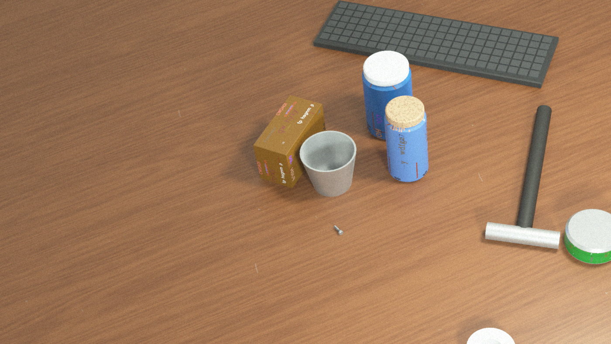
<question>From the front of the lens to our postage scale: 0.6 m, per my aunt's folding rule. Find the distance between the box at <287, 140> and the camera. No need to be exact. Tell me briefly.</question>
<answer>Estimated at 1.7 m.</answer>
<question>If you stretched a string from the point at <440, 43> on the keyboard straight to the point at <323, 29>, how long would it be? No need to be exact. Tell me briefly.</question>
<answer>Straight line: 0.2 m.</answer>
